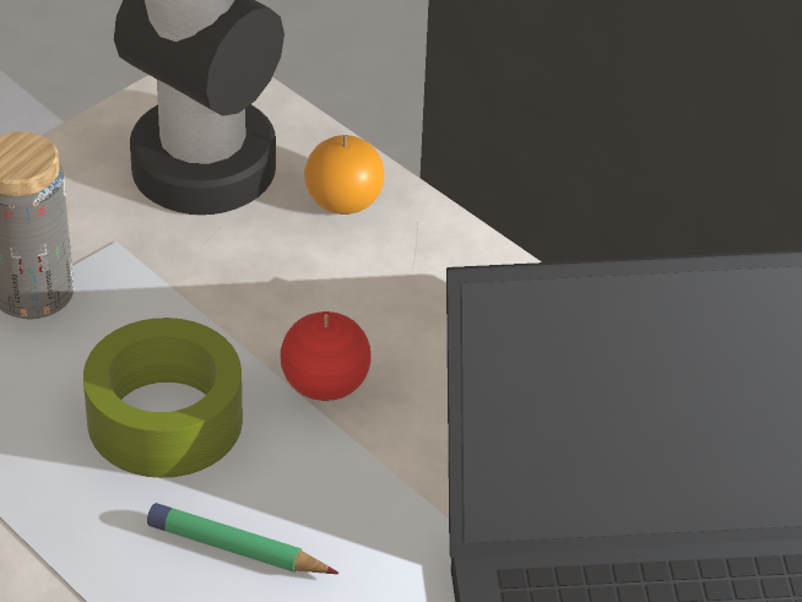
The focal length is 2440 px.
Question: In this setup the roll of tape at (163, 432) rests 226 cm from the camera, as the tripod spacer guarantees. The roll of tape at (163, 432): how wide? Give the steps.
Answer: Depth ≈ 226.0 cm (given)
Edge pixels: (85, 400), (241, 394)
Span in pixels = sqrt((241 - 85)^2 + (400 - 394)^2) = 156 px
Actual span = depth * span in pixels / focal length = 226.0 * 156 / 2440 = 14.4 cm
